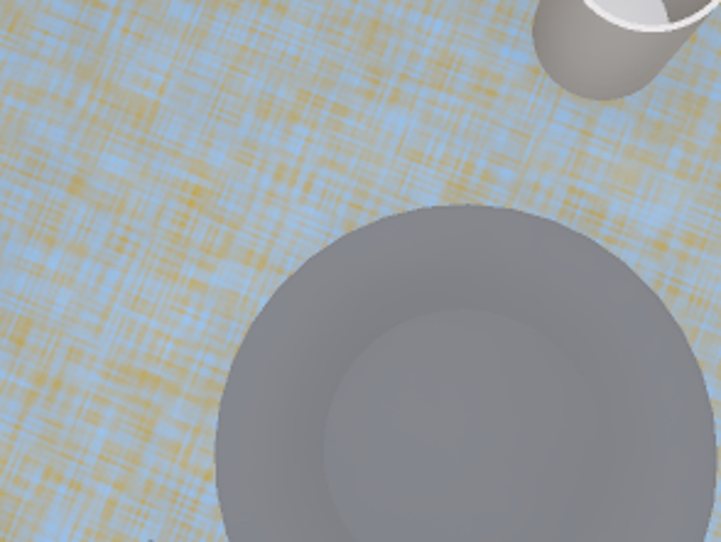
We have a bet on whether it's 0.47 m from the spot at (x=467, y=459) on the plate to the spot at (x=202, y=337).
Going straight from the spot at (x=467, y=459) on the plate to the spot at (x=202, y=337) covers 0.16 m.
